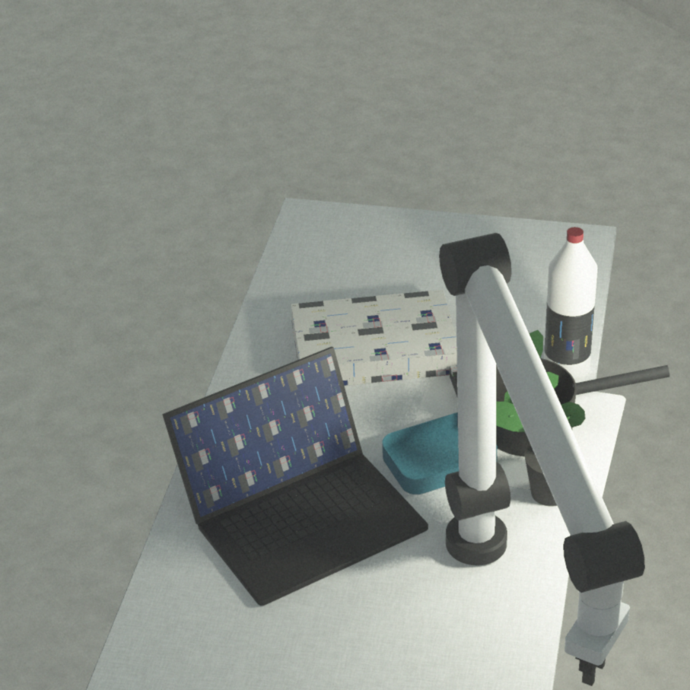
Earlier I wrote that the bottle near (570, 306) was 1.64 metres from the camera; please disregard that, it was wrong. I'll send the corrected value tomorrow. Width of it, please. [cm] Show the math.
Distance ≈ 318.2 cm
Endpoints: (547, 302), (594, 305)
Span in pixels = √((594 − 547)² + (305 − 302)²) = 47 px
Focal length ≈ 1740 px
Actual span = distance × span in pixels ÷ focal length = 318.2 × 47 ÷ 1740 = 8.6 cm
